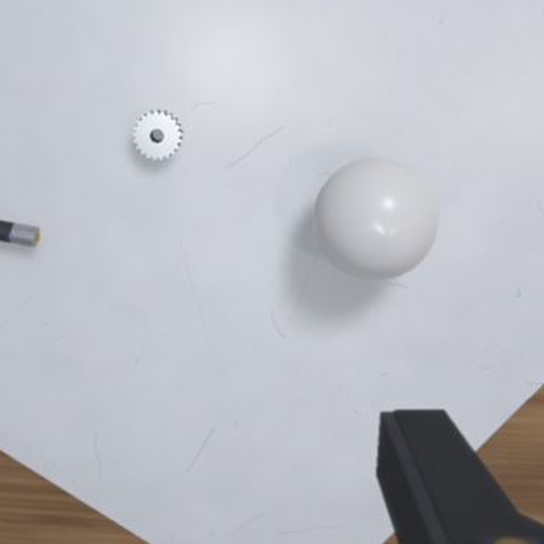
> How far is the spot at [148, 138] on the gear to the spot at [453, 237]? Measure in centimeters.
About 15.9 cm
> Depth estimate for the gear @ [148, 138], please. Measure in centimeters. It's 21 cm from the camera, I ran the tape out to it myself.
21 cm
